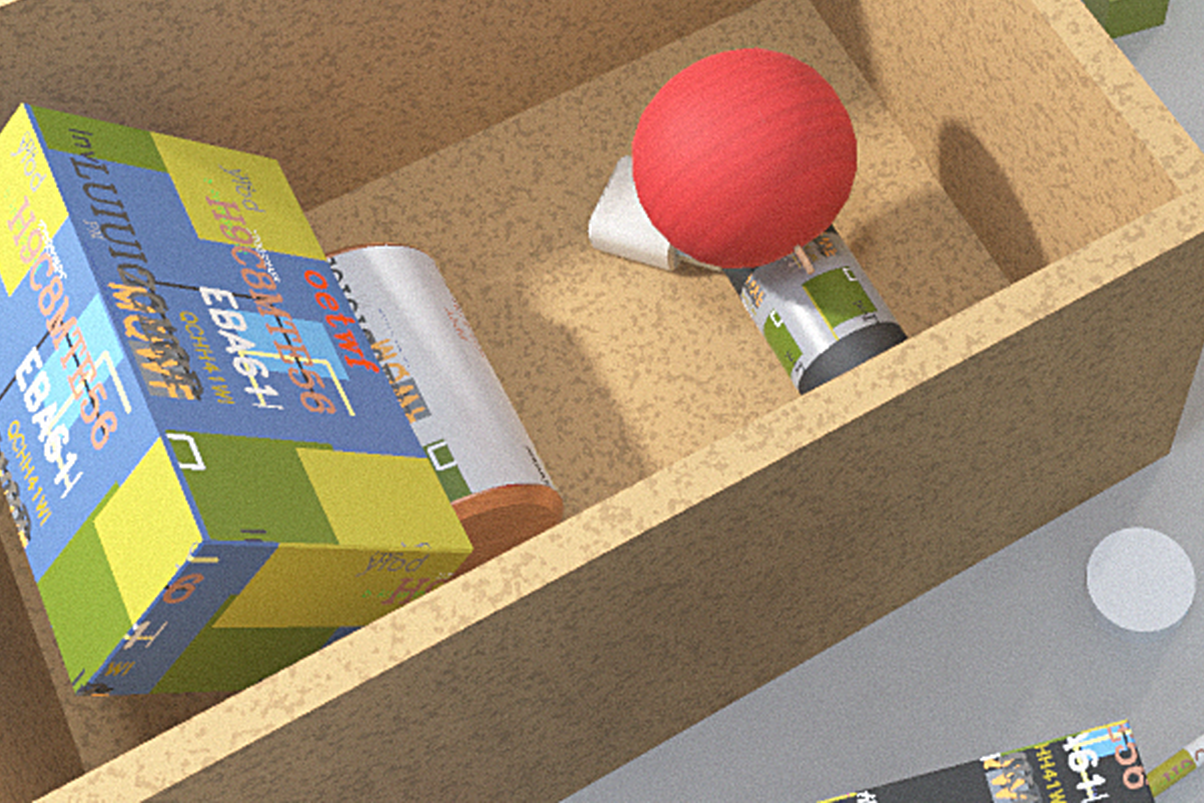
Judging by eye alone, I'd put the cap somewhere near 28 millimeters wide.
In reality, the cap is 36 millimeters wide.
